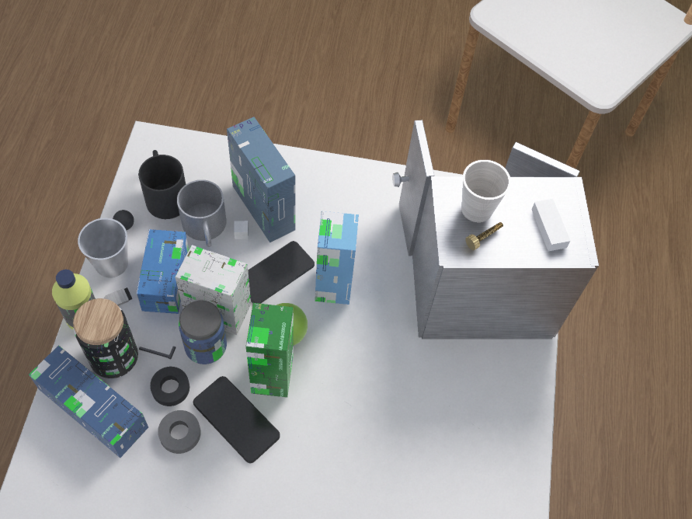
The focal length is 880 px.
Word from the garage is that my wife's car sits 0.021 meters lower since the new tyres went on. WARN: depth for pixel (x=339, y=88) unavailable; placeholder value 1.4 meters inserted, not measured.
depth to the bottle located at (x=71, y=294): 1.48 meters
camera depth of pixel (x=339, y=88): 2.67 meters
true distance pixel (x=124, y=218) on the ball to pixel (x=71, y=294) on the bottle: 0.23 meters
